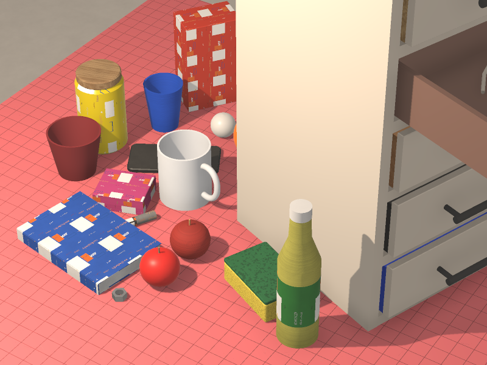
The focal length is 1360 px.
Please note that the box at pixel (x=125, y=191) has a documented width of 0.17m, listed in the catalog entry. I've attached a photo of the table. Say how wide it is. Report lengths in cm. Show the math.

Real size = 17.0 cm (from the question)
Answer: 17.0 cm
